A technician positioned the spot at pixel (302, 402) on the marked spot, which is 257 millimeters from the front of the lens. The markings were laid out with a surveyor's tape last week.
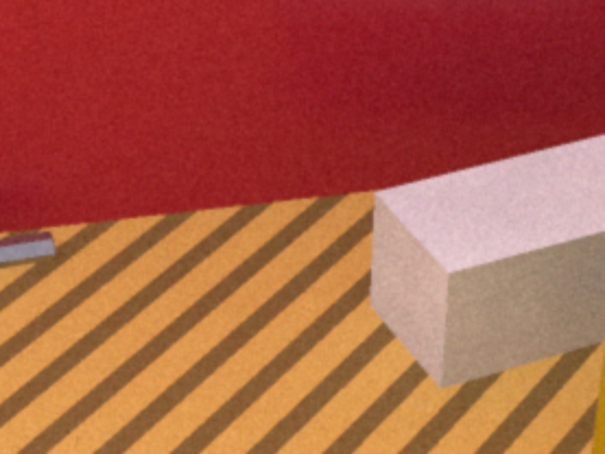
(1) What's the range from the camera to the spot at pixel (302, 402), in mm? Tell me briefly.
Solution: The spot at pixel (302, 402) is at a depth of 257 millimeters.
